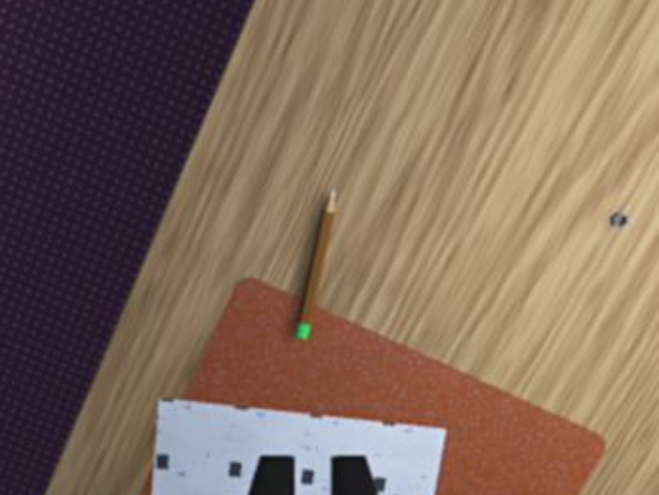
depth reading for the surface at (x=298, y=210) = 41 centimetres.
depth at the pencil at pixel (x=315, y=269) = 41 centimetres.
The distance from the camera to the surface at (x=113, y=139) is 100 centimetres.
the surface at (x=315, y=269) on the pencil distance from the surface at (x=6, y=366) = 89 centimetres.
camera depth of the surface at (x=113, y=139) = 100 centimetres.
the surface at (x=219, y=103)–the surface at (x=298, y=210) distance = 8 centimetres.
